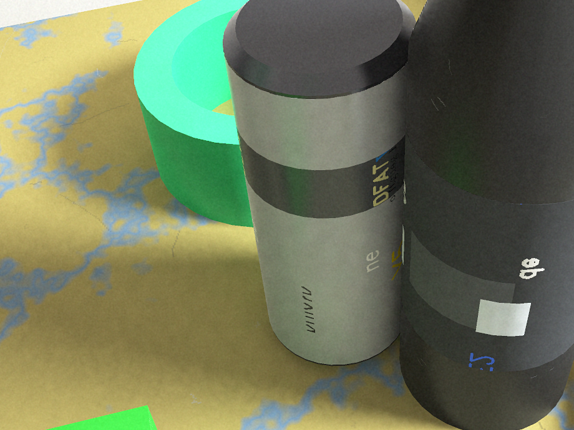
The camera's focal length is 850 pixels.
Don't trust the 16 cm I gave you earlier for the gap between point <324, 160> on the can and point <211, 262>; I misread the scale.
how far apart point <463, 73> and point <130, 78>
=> 27.8 cm
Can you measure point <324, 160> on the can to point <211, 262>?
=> 13.1 cm
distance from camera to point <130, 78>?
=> 43.6 cm
